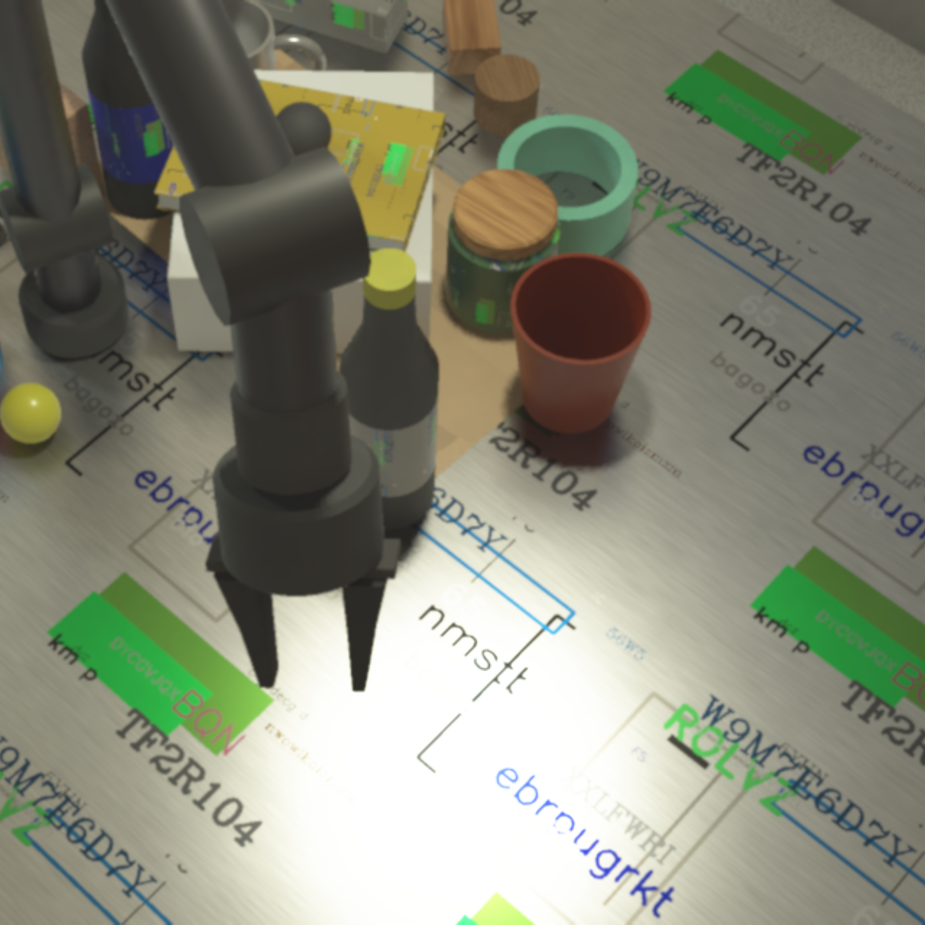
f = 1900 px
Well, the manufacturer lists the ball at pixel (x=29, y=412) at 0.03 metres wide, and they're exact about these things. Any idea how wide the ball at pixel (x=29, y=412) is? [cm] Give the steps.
Actual size = 3.0 cm (as stated)
So the width is 3.0 cm.
